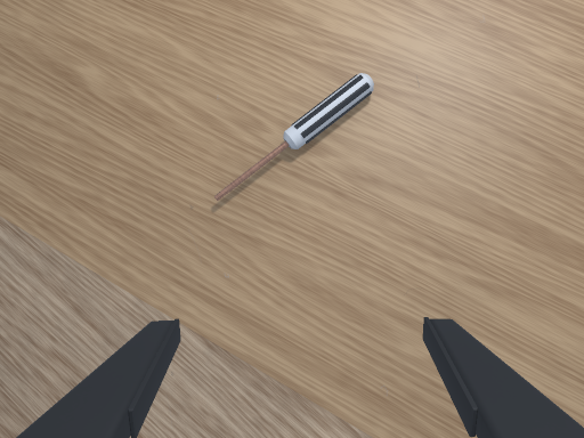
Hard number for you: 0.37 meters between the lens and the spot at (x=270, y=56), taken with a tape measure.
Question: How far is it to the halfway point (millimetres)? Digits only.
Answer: 185

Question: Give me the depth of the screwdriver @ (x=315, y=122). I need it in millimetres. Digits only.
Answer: 339

